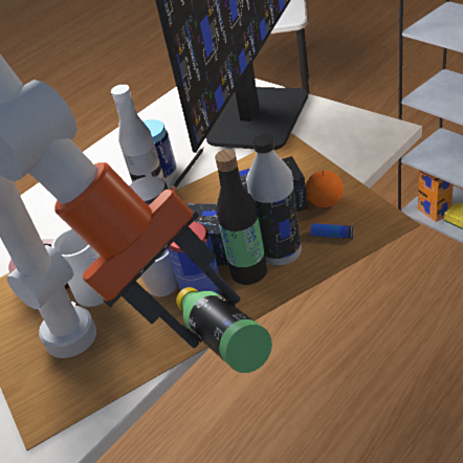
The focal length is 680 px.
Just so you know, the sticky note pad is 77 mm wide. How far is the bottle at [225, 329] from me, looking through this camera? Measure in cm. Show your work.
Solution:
Actual size ≈ 4.9 cm
Edges: (206, 345), (238, 309)
Size in the image = √((238 − 206)² + (345 − 309)²) = 48 px
Depth = focal length × actual size ÷ size in the image = 680 × 4.9 ÷ 48 = 69.4 cm
